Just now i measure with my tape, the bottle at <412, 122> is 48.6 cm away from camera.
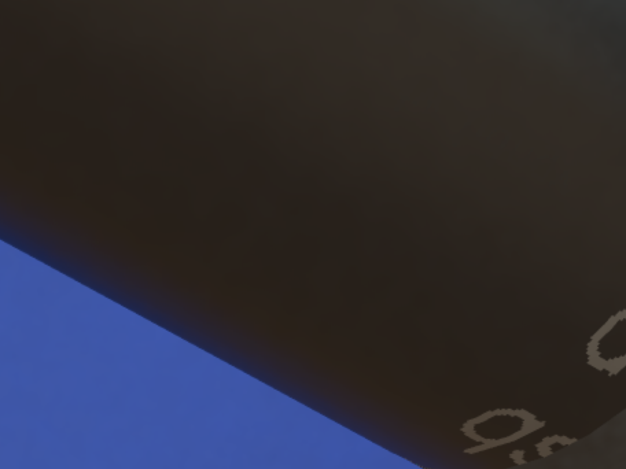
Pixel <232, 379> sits 82.4 cm from the camera.
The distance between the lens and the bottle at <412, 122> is 48.6 cm.
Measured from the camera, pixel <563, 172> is 49.6 cm away.
